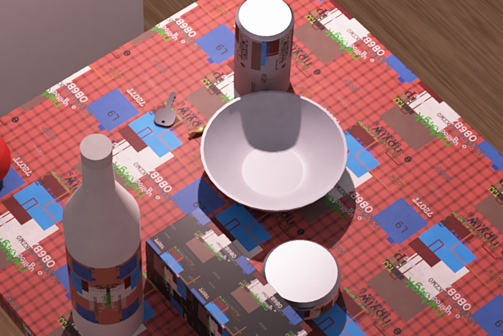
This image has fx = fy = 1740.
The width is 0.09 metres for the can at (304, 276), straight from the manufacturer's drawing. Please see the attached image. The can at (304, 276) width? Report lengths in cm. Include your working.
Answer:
Actual size ≈ 9.0 cm (your figure)
So the width is 9.0 cm.
